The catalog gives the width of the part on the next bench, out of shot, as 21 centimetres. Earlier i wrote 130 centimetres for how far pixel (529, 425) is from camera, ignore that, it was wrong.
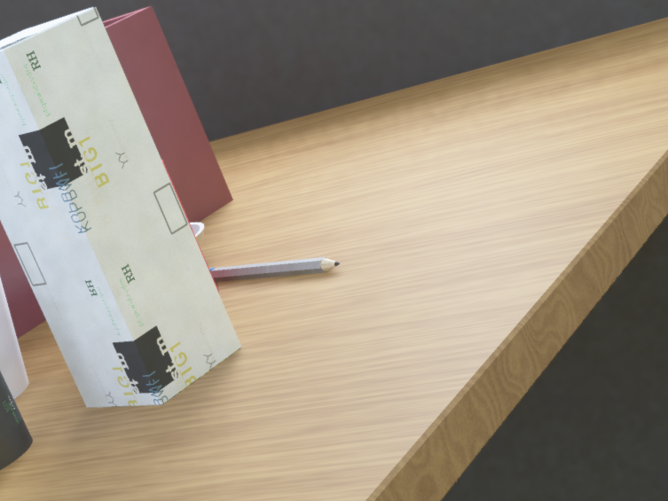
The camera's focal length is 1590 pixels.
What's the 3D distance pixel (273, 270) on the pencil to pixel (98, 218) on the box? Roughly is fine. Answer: 20 centimetres
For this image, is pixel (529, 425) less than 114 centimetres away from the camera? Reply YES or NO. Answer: NO
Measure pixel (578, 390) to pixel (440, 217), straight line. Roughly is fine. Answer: 57 centimetres
